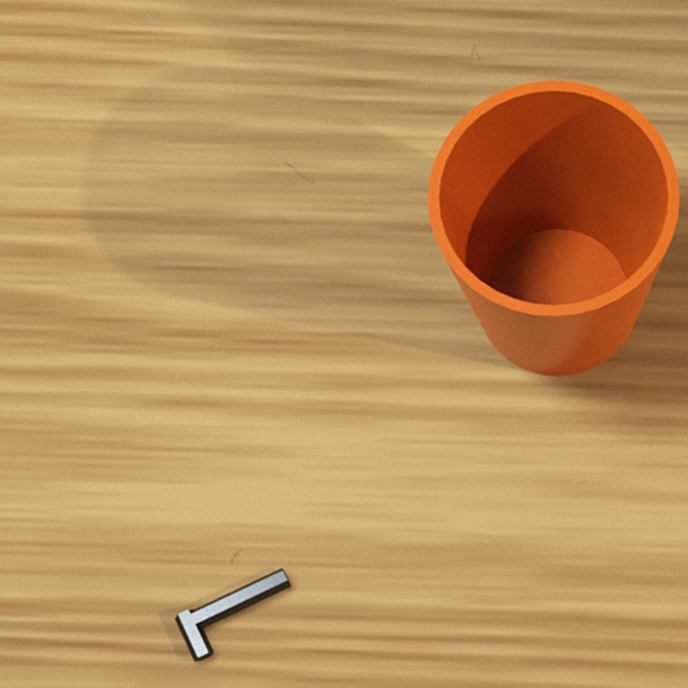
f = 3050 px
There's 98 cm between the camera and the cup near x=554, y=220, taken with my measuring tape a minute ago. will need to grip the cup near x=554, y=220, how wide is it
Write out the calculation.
Distance: about 98.0 cm (as stated)
Endpoints: (432, 171), (656, 270)
Span in pixels = sqrt((656 - 432)^2 + (270 - 171)^2) = 245 px
Real span = distance * span in pixels / focal length = 98.0 * 245 / 3050 = 7.9 cm
